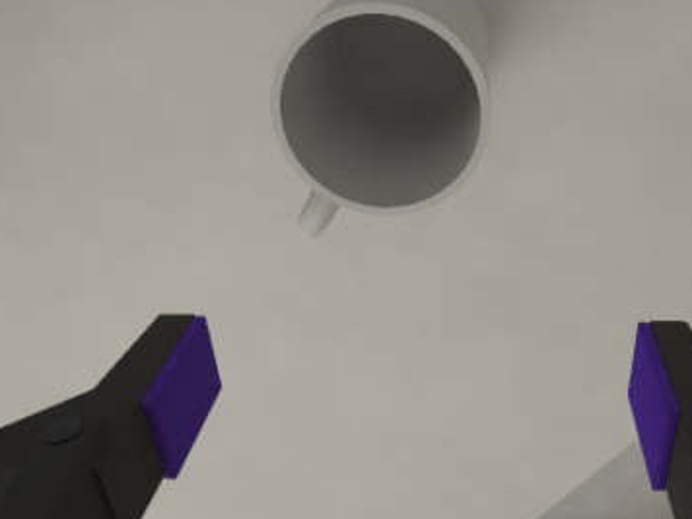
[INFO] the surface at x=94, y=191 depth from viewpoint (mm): 353
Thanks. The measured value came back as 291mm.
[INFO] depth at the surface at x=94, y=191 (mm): 291
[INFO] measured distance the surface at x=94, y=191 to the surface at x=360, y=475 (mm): 184
